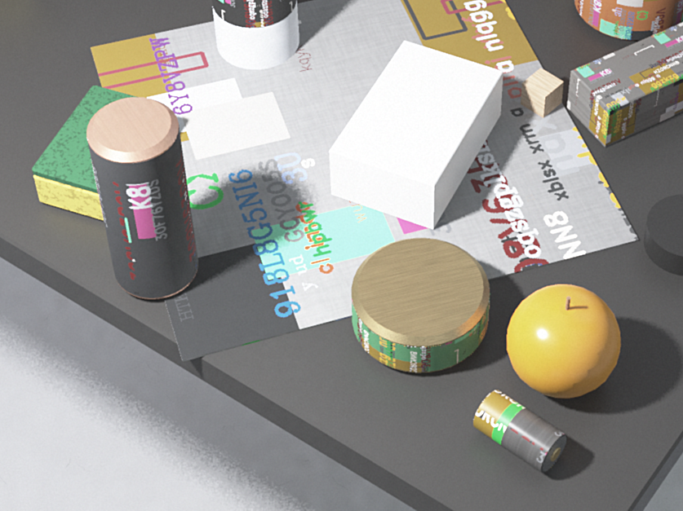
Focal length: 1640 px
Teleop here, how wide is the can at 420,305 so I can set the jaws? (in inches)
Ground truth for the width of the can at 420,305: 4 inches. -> 4 inches
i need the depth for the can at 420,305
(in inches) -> 48 inches
